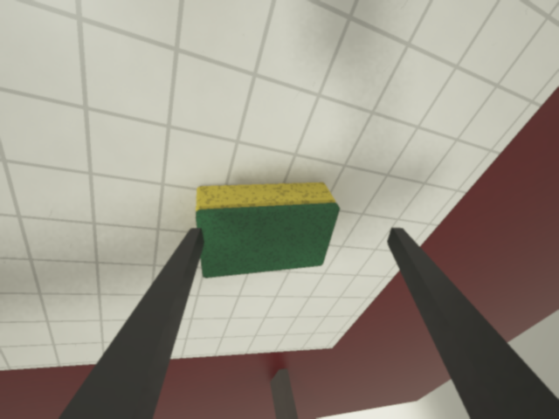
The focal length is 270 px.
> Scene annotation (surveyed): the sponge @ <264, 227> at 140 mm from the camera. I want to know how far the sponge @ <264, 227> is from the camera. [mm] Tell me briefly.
The depth of the sponge @ <264, 227> is 140 mm.
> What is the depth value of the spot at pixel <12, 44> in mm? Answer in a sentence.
Seen from the camera, the spot at pixel <12, 44> lies at a depth of 95 mm.
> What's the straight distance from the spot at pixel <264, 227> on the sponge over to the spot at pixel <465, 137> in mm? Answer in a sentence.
The distance from the spot at pixel <264, 227> on the sponge to the spot at pixel <465, 137> is 134 mm.
